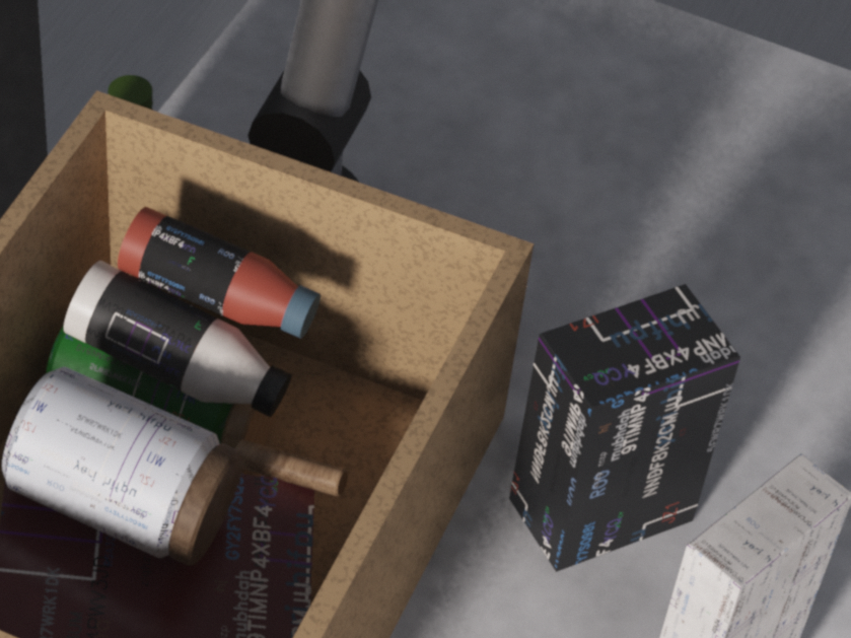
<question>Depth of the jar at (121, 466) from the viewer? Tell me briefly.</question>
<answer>Somewhere near 1.33 metres.</answer>
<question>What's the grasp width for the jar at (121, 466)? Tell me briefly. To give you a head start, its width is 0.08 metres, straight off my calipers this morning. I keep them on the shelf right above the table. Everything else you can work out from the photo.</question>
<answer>0.08 metres wide.</answer>
